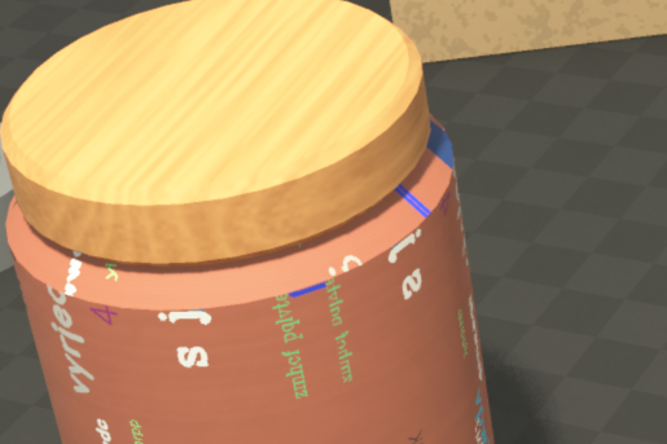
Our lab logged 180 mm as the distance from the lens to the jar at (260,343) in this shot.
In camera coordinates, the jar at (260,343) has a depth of 180 mm.
